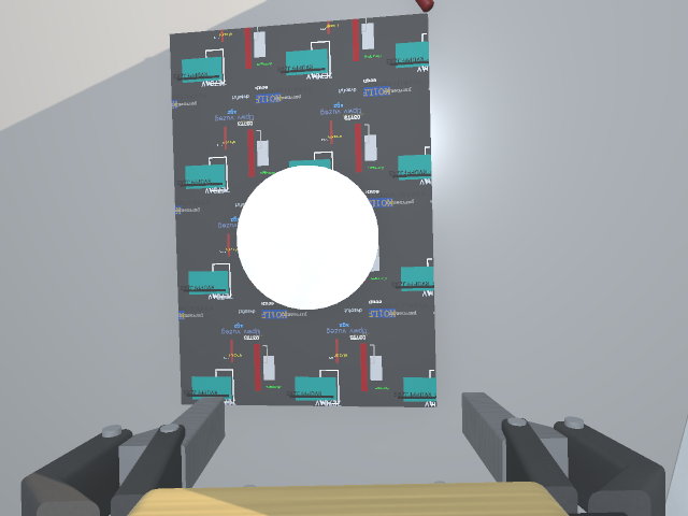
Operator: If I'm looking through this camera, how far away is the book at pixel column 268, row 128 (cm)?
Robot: 28 centimetres
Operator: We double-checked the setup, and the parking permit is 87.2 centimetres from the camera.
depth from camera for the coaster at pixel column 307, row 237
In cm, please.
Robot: 27.5 centimetres
